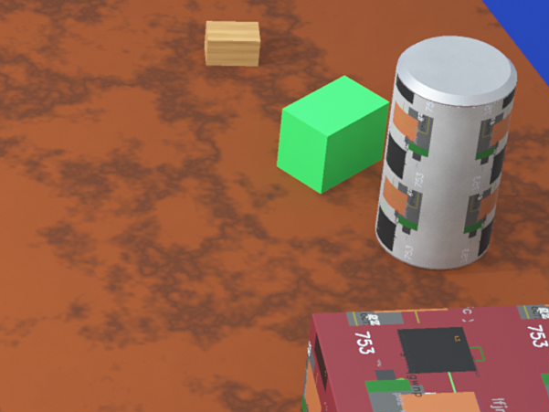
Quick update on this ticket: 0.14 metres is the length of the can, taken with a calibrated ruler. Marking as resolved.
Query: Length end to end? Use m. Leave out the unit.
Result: 0.14
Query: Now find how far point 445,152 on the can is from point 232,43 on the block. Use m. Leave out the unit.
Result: 0.25
